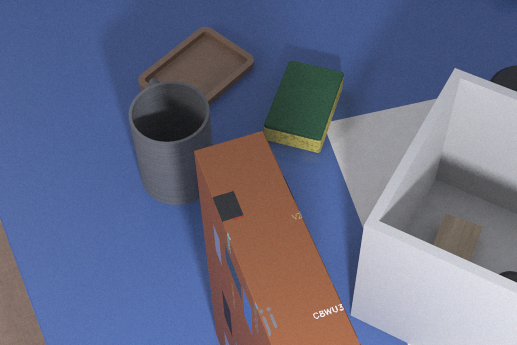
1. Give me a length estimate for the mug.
134 millimetres
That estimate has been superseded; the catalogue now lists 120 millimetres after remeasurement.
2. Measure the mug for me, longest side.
120 millimetres
